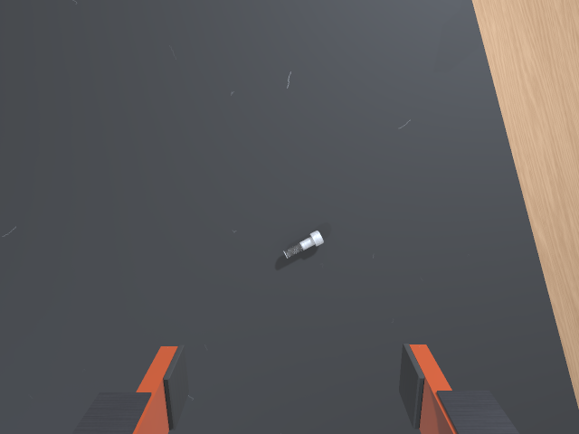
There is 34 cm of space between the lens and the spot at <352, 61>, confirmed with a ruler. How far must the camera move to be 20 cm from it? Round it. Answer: 14 cm.
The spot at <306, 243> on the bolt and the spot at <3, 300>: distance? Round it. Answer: Roughly 26 cm.
